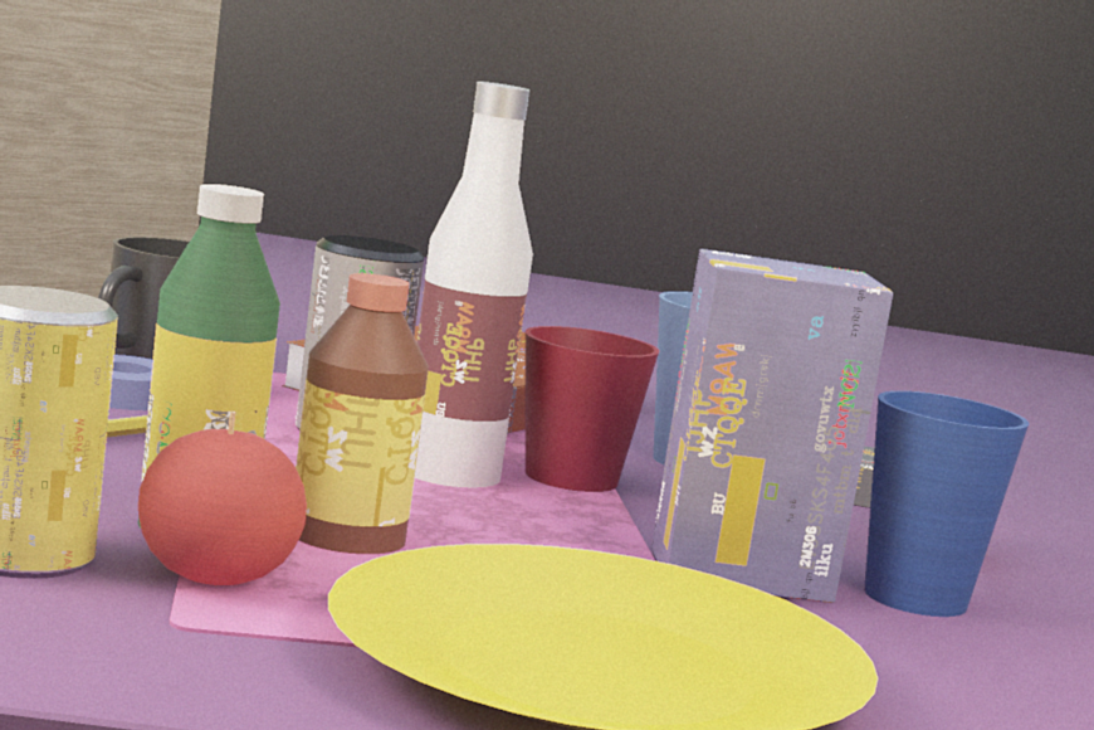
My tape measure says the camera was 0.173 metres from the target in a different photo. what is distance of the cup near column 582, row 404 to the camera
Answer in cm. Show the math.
Actual span: about 6.8 cm
Opposite edges: (526, 402), (638, 418)
Span in the image = sqrt((638 - 526)^2 + (418 - 402)^2) = 113 px
Focal length: about 1930 px
Depth = focal length * actual span / span in the image = 1930 * 6.8 / 113 = 116.1 cm
